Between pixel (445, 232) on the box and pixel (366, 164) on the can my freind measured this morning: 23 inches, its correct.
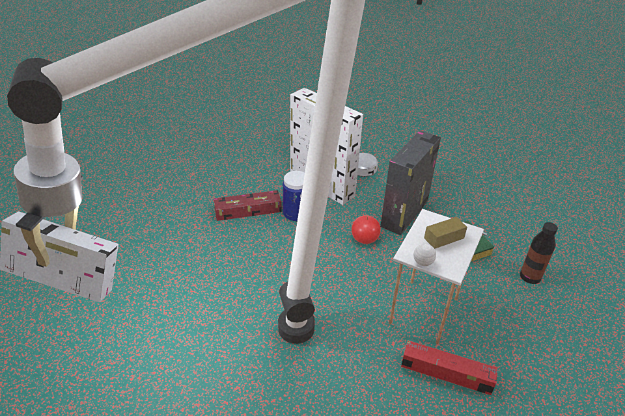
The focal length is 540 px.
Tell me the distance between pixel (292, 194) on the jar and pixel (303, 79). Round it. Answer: 34 inches
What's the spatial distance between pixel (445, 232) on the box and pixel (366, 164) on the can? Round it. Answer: 23 inches
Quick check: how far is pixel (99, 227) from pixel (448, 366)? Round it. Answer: 37 inches
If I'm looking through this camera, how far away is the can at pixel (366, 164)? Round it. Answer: 64 inches
